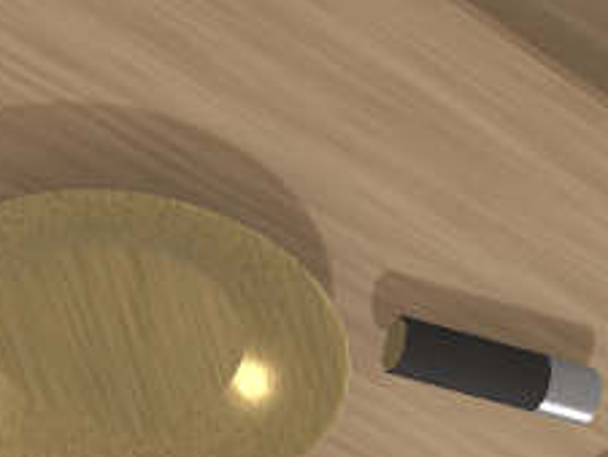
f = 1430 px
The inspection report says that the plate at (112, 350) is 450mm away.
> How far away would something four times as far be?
1800mm
